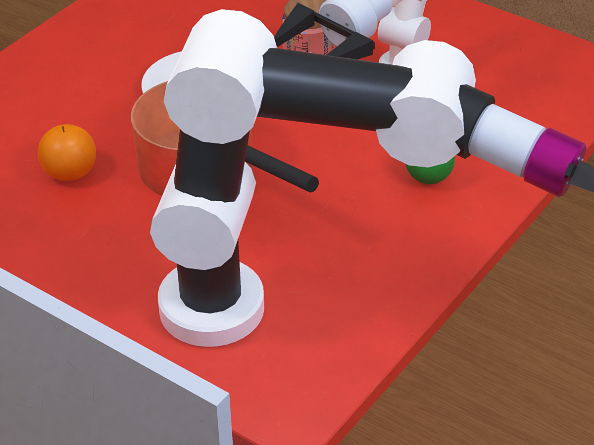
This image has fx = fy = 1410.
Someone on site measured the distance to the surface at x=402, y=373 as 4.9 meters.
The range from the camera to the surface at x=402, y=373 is 4.9 meters.
